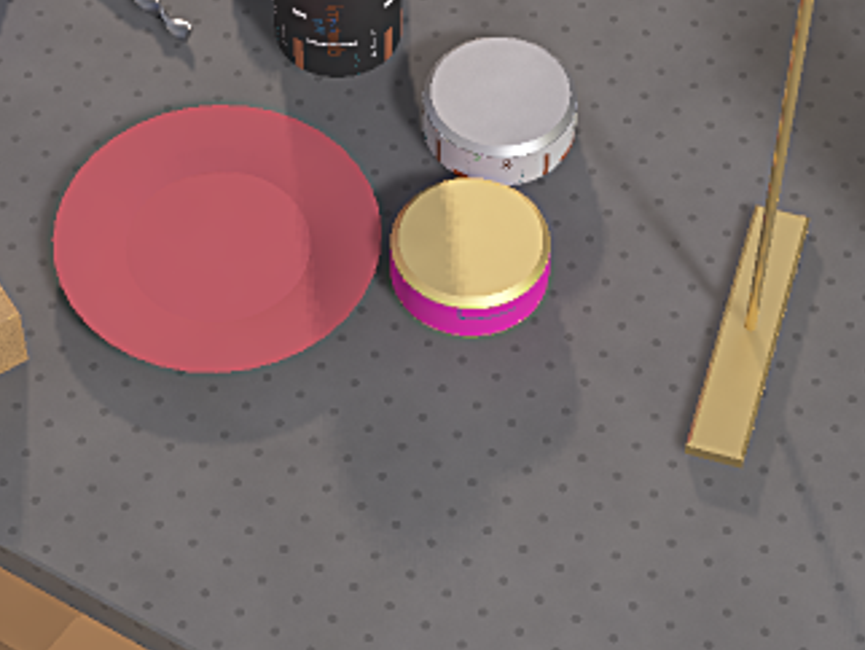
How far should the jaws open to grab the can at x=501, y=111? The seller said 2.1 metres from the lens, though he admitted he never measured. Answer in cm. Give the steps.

Depth: about 156.7 cm
Opposite edges: (425, 111), (576, 111)
Apparent size = 576 - 425 = 151 px
Focal length: about 2850 px
Actual size = depth * apparent size / focal length = 156.7 * 151 / 2850 = 8.3 cm
